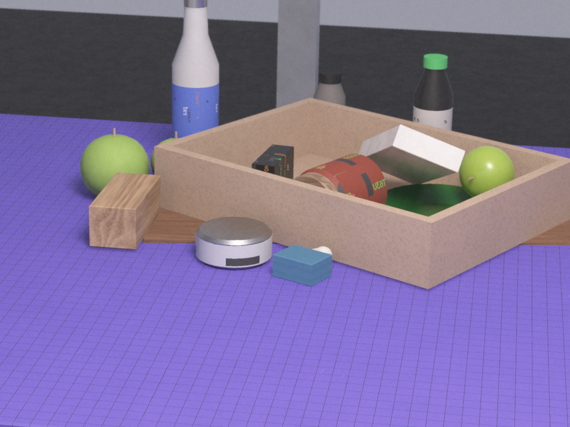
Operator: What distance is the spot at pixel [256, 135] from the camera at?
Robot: about 2.08 m
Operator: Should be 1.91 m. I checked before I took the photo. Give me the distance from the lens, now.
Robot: 1.91 m
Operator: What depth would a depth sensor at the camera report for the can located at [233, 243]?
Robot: about 1.63 m
